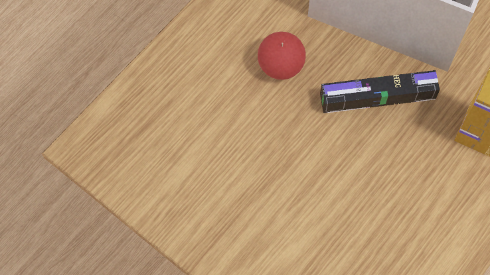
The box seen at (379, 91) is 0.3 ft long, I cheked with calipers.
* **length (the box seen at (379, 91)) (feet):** 0.3
